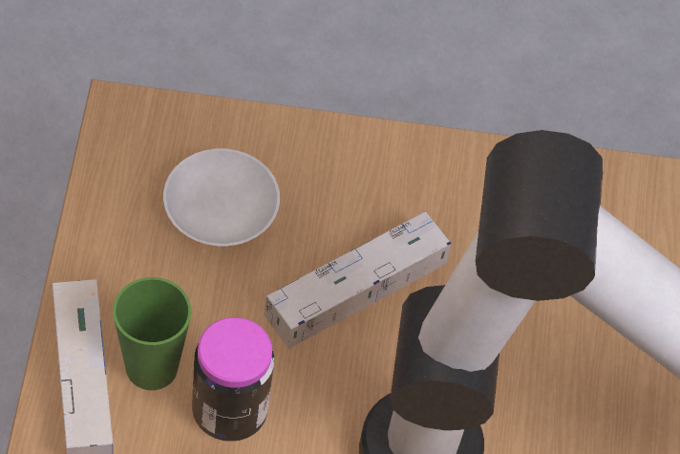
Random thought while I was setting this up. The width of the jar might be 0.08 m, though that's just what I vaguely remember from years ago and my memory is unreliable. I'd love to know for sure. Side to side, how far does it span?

0.07 m.

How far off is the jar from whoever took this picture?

1.74 m.

